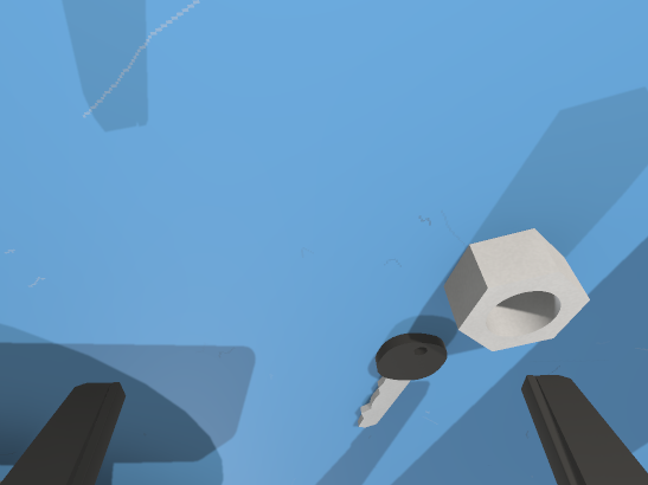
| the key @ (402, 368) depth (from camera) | 0.142 metres. |
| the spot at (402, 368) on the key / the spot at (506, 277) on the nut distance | 0.051 metres. |
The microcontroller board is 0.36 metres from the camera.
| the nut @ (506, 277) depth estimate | 0.103 metres. |
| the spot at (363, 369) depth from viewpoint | 0.147 metres. |
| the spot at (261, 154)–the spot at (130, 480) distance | 0.161 metres. |
